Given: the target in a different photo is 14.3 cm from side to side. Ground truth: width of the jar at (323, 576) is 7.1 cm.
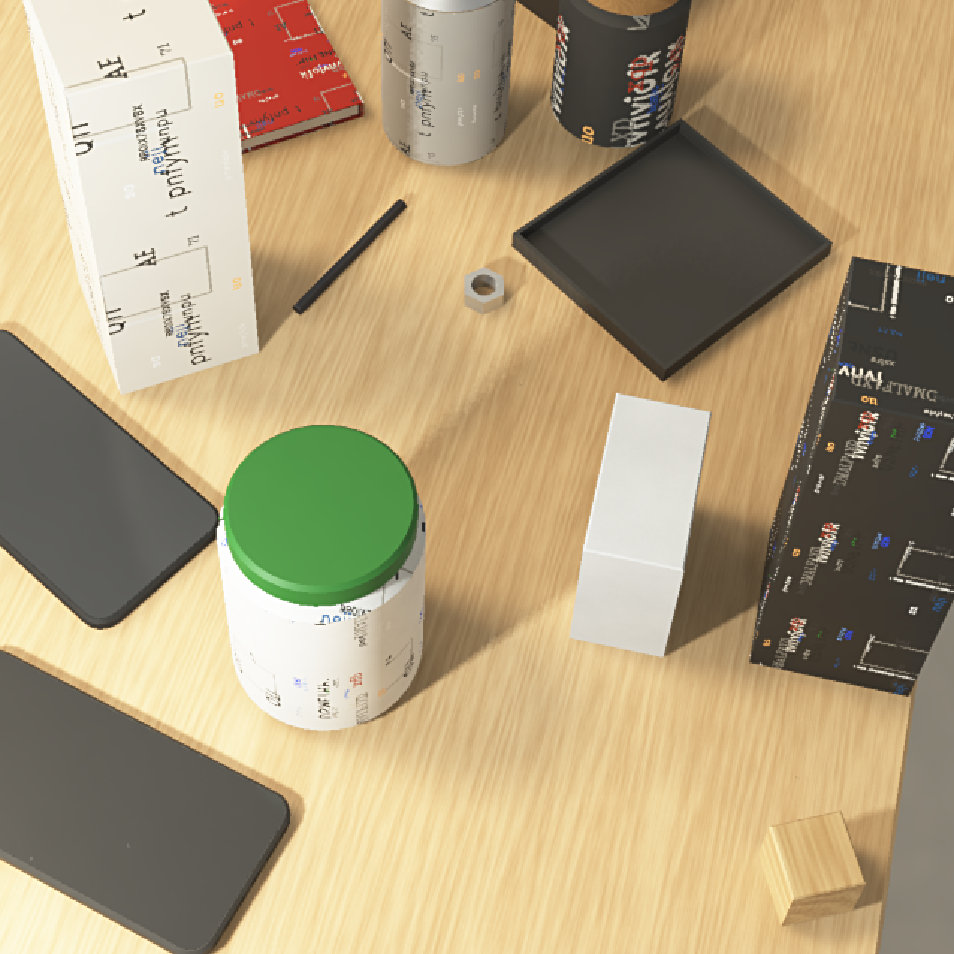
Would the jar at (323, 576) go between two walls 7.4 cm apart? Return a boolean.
true
